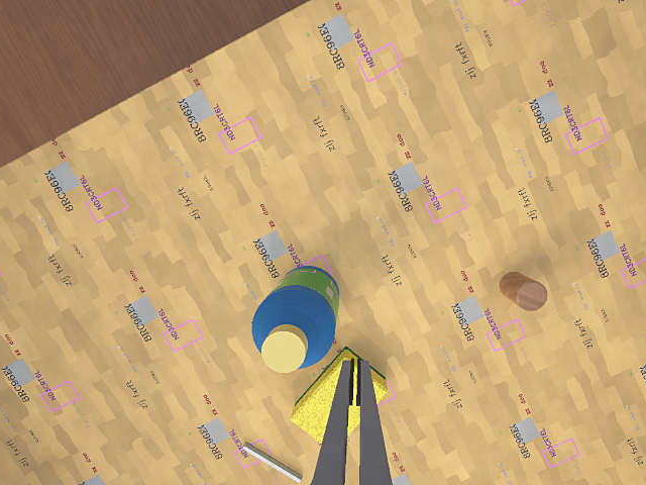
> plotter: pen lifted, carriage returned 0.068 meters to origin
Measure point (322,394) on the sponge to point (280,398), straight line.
0.06 meters.
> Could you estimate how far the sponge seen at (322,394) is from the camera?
0.371 meters.
